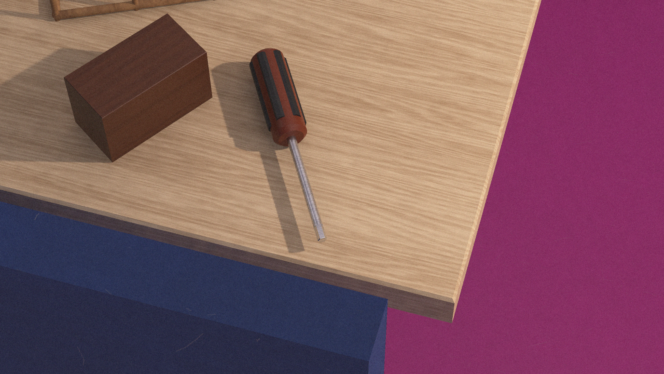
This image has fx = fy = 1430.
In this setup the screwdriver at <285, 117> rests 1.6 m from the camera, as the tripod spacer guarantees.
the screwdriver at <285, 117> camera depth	1.6 m
